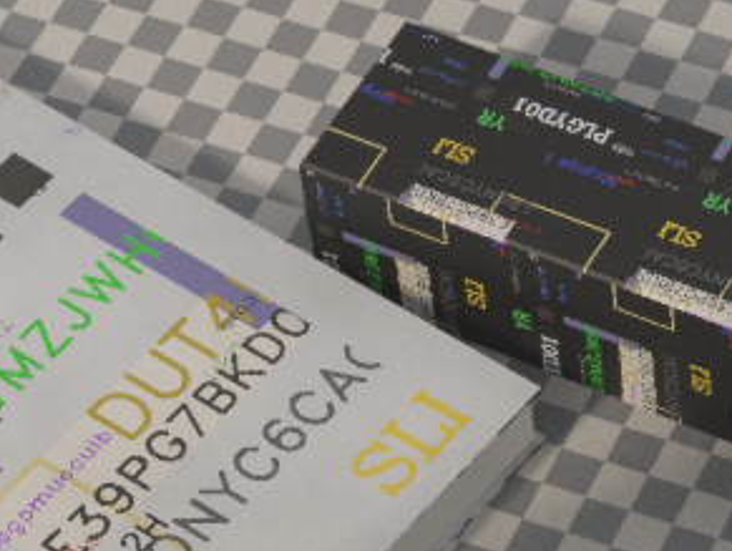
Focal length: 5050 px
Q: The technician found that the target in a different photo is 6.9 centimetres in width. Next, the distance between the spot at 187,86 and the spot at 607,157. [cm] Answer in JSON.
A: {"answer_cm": 12}
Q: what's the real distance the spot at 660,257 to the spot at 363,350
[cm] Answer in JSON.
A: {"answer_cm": 7}
